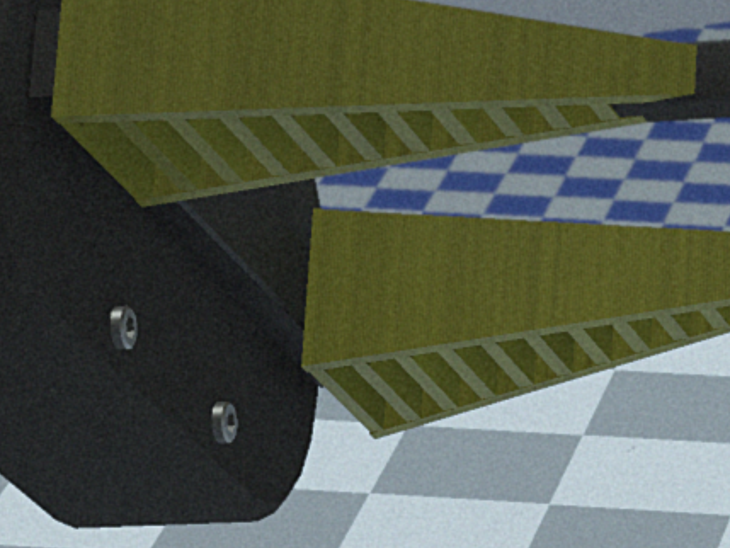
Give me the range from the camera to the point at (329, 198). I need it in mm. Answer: 3482 millimeters.
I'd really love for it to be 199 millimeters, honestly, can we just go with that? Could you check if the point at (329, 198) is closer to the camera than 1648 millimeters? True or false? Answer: False.
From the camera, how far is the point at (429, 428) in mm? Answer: 1038 millimeters.
